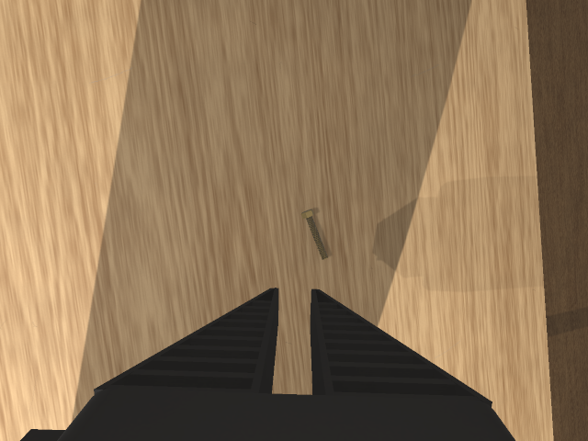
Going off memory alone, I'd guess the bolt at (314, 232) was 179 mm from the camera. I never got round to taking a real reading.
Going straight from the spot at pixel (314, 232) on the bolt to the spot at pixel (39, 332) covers 177 mm.
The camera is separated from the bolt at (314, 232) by 247 mm.
